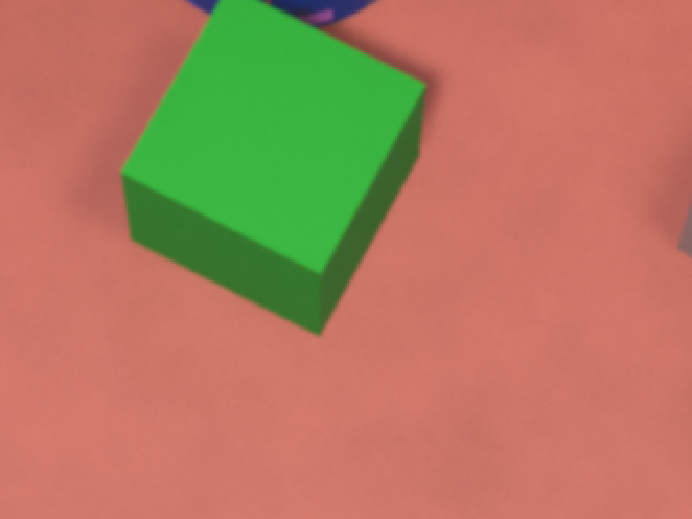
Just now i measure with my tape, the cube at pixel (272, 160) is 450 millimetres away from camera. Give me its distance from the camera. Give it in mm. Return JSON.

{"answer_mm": 450}

